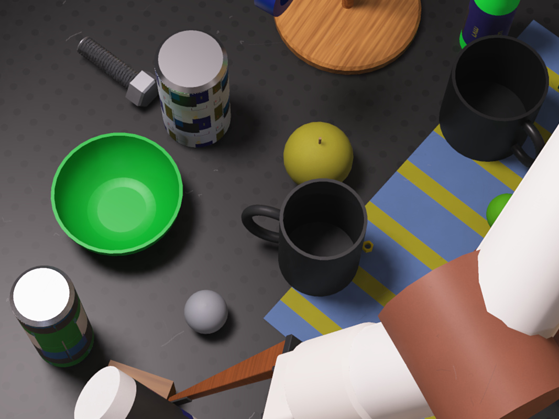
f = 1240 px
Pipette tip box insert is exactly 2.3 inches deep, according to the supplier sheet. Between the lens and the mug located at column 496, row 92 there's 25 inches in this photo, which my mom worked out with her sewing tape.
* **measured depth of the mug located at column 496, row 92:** 25 inches
